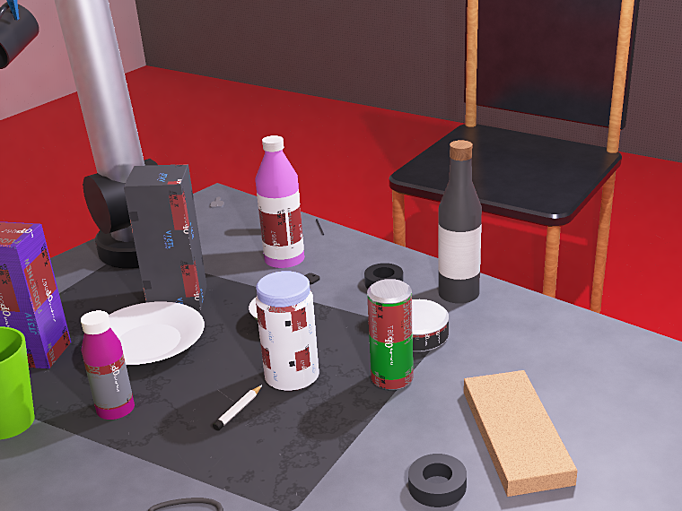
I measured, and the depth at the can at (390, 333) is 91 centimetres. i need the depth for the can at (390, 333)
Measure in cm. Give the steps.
Depth ≈ 91.0 cm (from the question)
There's nothing to calculate: the depth is 91.0 cm.
